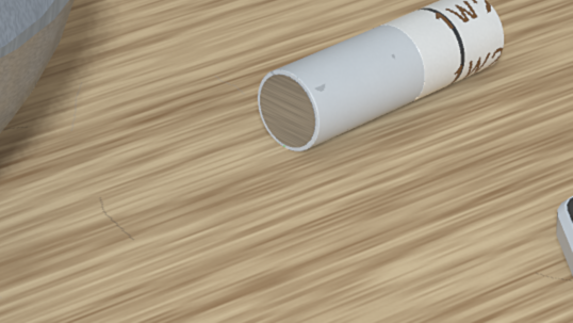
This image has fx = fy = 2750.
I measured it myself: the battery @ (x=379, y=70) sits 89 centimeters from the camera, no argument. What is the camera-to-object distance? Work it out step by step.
Depth ≈ 89.0 cm (given)
Answer: 89.0 cm
